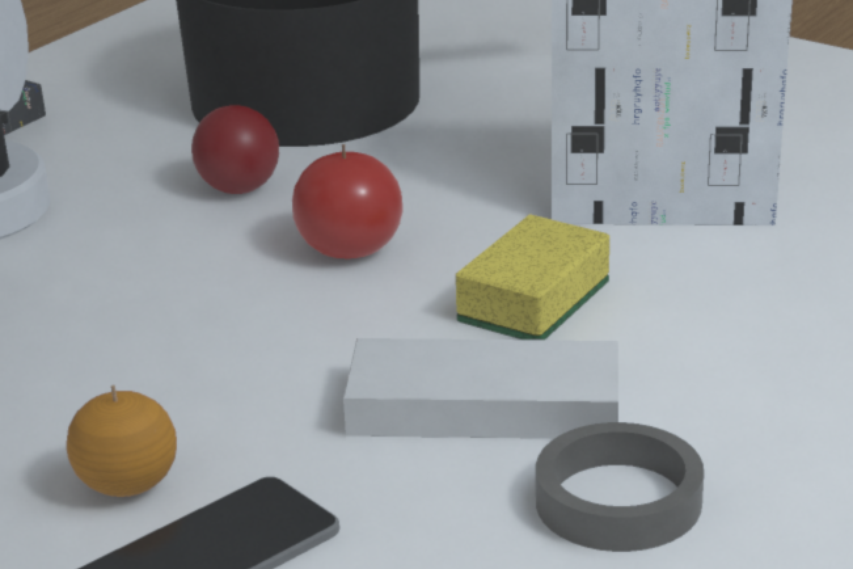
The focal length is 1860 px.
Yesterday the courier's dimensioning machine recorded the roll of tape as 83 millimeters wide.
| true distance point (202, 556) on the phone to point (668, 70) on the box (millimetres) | 452 |
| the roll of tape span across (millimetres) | 83 |
